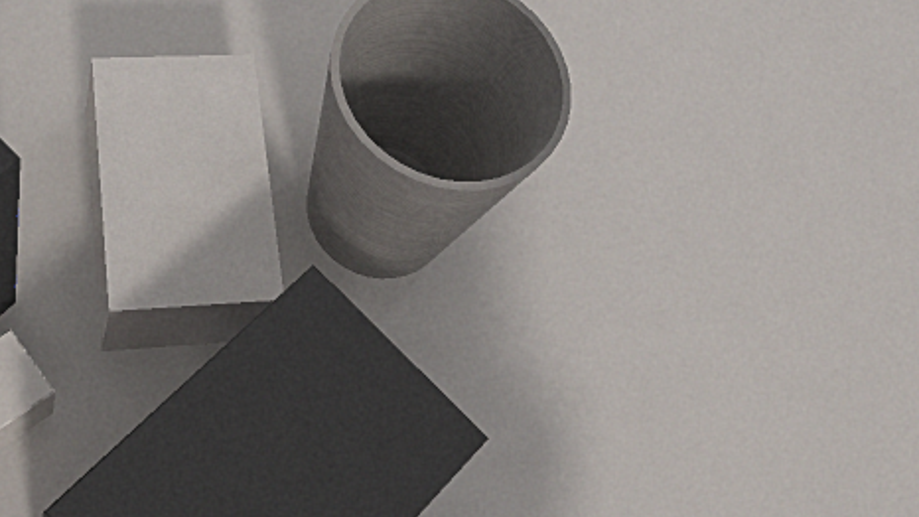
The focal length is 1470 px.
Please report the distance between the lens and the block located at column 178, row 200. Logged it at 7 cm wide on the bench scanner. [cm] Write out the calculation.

Actual size = 7.0 cm (as stated)
Endpoints: (93, 205), (268, 193)
Apparent size = √((268 − 93)² + (205 − 193)²) = 175 px
Distance from the camera = focal length × actual size / apparent size = 1470 × 7.0 / 175 = 58.8 cm
